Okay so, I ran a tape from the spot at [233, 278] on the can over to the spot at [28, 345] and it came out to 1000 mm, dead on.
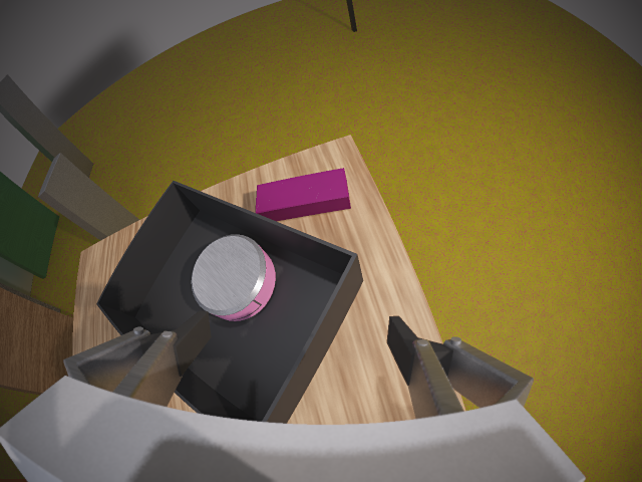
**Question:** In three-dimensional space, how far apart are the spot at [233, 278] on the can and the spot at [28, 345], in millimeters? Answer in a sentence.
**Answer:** The Euclidean distance from the spot at [233, 278] on the can to the spot at [28, 345] measures 1000 mm.

